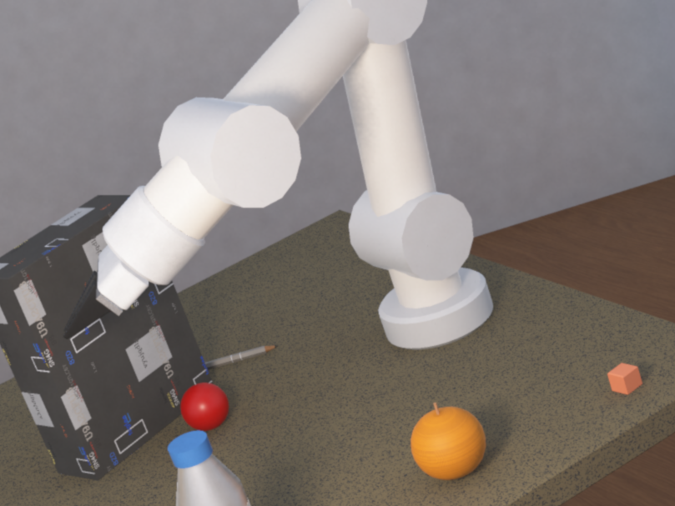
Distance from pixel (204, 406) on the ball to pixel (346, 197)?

2.47 m

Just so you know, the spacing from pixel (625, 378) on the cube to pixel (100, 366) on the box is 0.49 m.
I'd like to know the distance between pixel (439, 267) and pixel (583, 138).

2.46 m

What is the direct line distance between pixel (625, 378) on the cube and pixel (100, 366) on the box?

0.49 m

